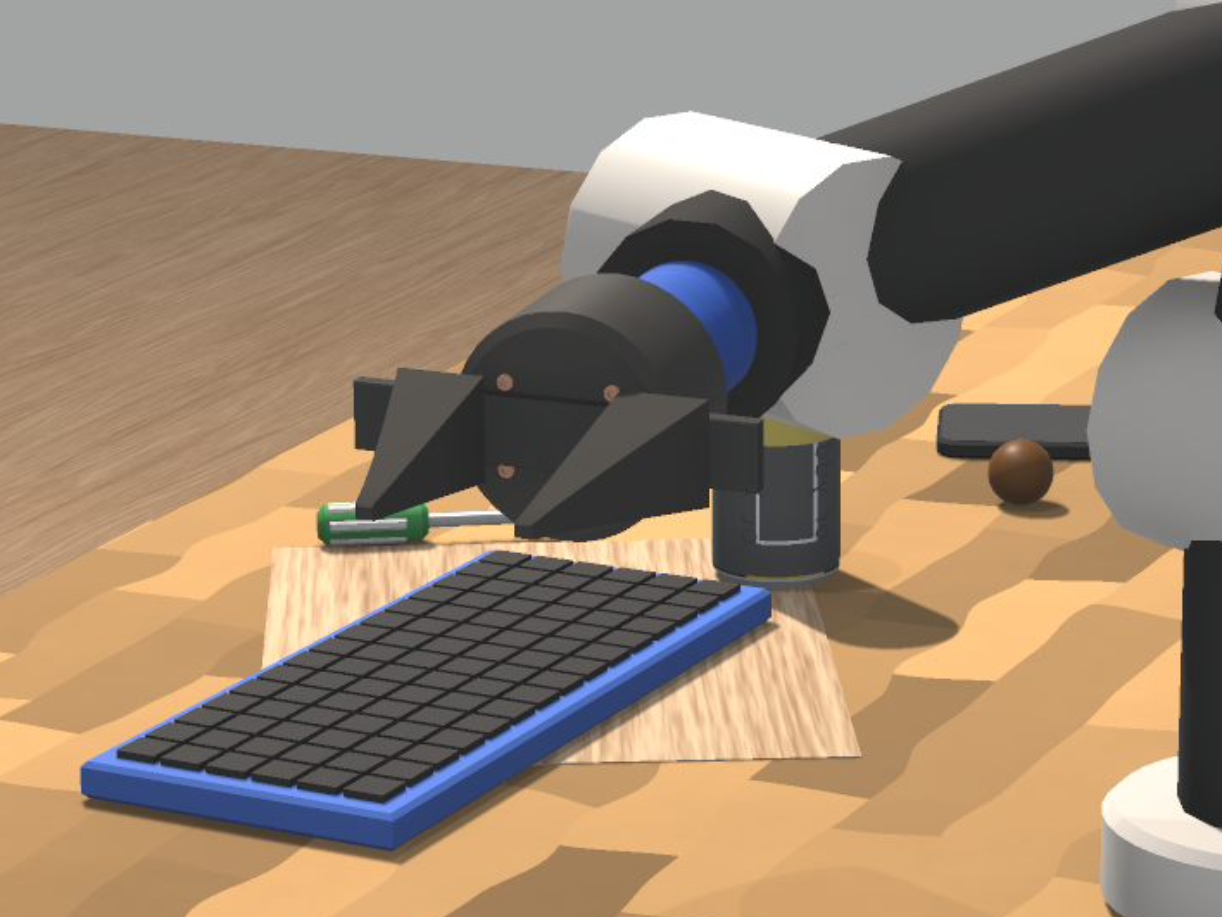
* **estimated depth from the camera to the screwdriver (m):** 1.96
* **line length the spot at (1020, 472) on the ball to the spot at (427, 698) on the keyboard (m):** 0.39
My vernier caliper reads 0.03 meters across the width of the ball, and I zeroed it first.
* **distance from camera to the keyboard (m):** 1.86
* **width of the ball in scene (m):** 0.03
